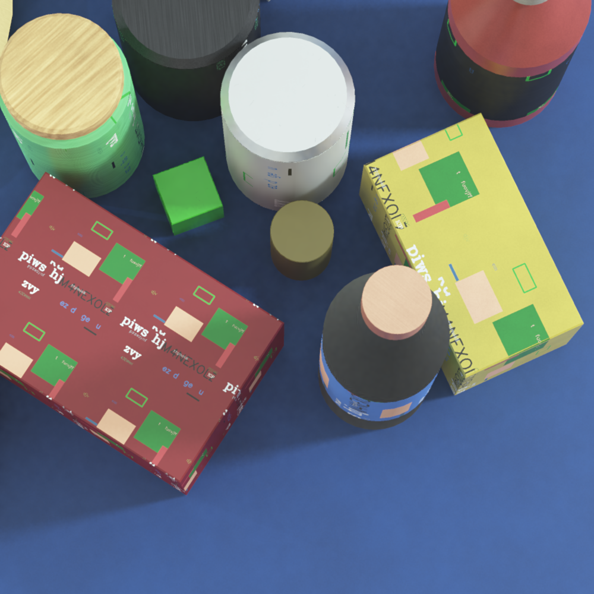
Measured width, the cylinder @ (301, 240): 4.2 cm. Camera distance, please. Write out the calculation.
Physical span: about 4.2 cm (given)
Opposite edges: (270, 240), (332, 240)
Span in the image = 332 - 270 = 62 px
Focal length: about 2150 px
Depth = focal length * physical span / span in the image = 2150 * 4.2 / 62 = 145.6 cm
